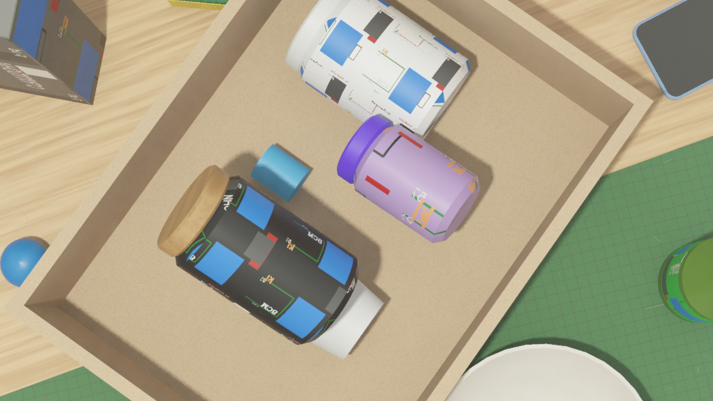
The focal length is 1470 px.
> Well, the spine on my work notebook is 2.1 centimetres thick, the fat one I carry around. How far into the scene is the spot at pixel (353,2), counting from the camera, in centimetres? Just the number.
112.4
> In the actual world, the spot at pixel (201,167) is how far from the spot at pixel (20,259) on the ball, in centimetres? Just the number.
16.2
